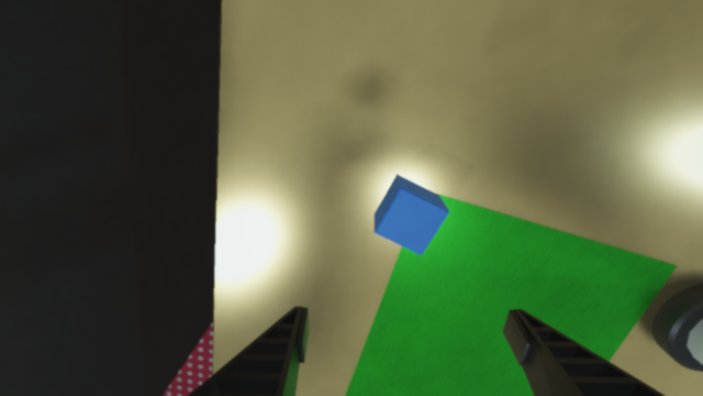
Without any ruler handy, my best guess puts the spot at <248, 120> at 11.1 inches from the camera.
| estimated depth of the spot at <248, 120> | 11.3 inches |
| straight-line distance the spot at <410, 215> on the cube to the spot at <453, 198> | 2.5 inches |
